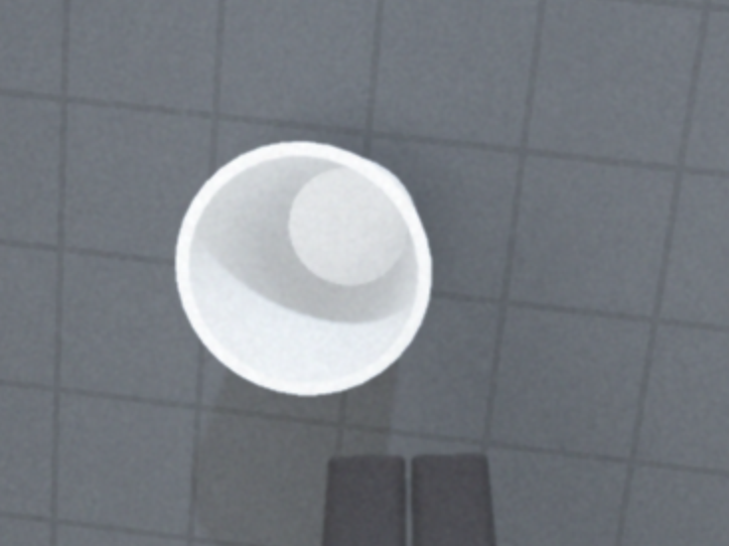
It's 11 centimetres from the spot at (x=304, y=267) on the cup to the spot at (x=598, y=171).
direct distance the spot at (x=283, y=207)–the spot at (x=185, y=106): 5.2 centimetres
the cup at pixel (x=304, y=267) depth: 32.6 centimetres
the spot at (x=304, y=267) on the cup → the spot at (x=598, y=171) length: 11 centimetres
